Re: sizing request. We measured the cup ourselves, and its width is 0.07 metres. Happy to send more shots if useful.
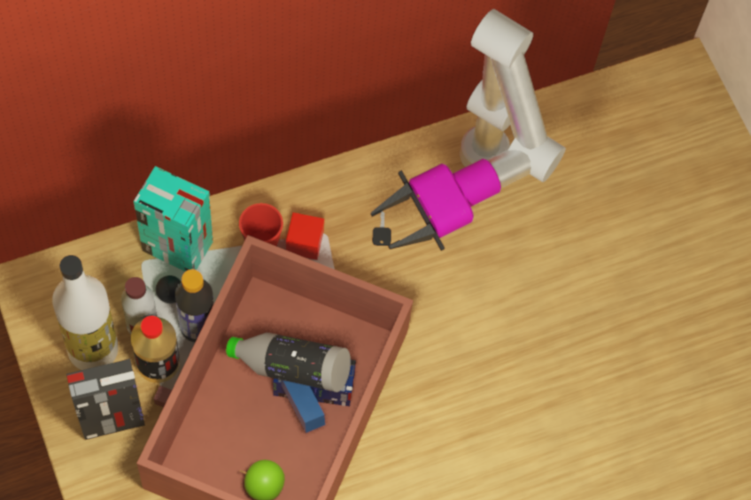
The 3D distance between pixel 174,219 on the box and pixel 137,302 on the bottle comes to 0.14 metres.
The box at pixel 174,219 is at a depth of 2.68 metres.
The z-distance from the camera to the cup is 2.85 metres.
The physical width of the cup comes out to 0.07 metres.
